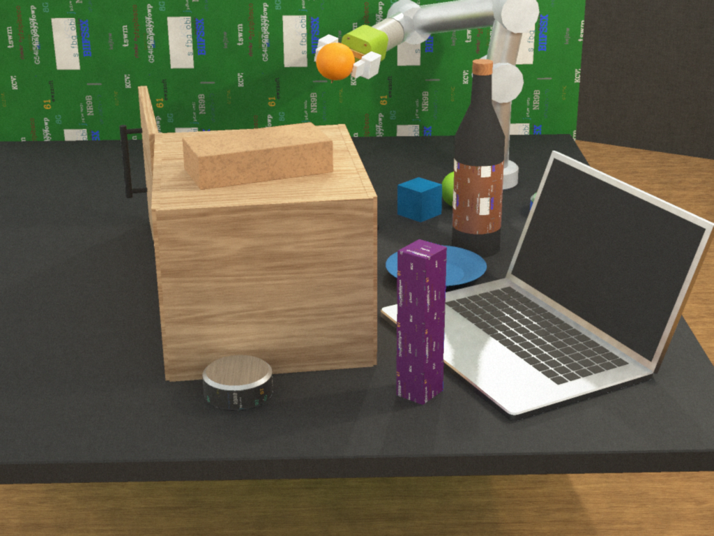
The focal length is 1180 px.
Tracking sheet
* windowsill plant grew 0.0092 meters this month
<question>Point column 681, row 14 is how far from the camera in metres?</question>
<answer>4.41</answer>
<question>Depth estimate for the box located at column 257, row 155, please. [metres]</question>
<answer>1.46</answer>
